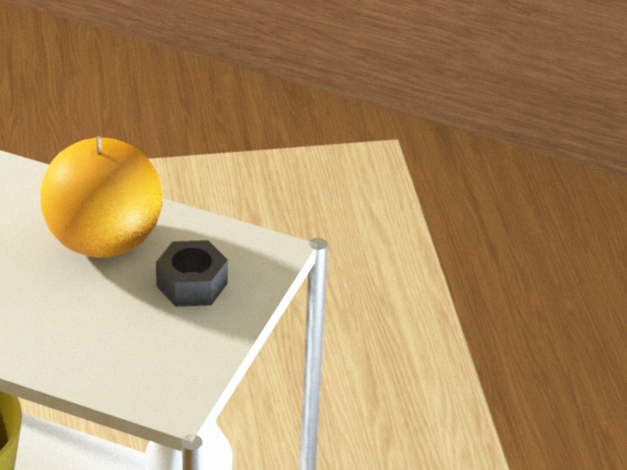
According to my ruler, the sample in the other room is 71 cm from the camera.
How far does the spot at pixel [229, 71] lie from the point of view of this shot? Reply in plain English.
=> The distance between the lens and the spot at pixel [229, 71] is 359.6 cm.
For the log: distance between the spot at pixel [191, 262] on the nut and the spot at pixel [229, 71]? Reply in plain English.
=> The vector from the spot at pixel [191, 262] on the nut to the spot at pixel [229, 71] has a length of 264.8 cm.
